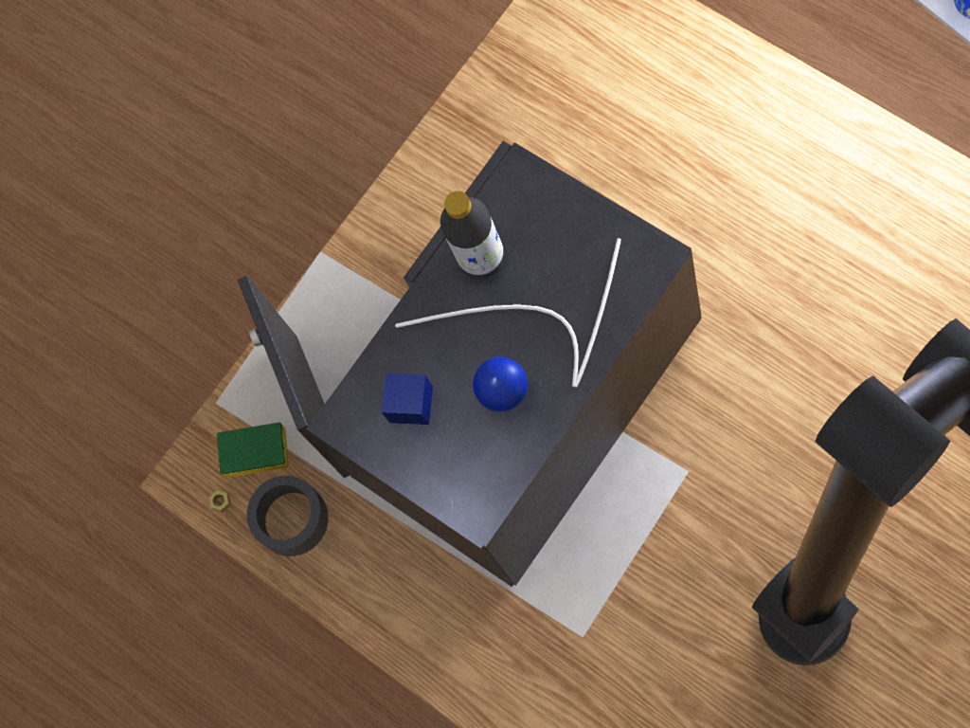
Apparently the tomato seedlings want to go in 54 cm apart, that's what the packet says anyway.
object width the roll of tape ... 11 cm.
